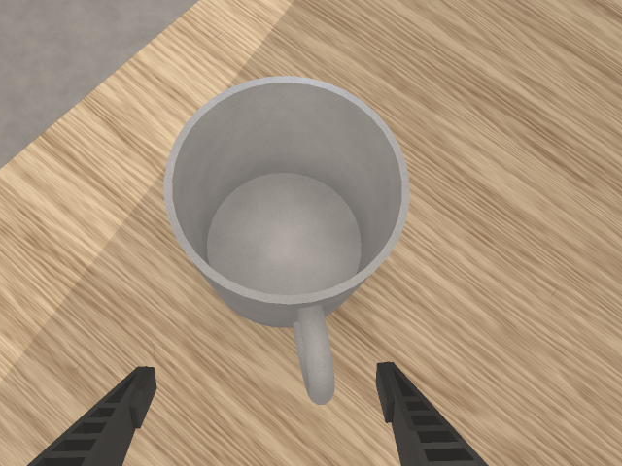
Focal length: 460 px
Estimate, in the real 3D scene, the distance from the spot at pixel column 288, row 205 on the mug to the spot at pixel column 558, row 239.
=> About 160mm apart.
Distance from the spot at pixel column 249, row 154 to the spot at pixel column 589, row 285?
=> I get 206mm.
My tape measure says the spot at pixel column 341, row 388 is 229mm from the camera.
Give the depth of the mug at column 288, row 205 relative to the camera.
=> The depth is 251mm.
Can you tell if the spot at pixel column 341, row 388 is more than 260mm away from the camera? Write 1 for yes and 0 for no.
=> 0
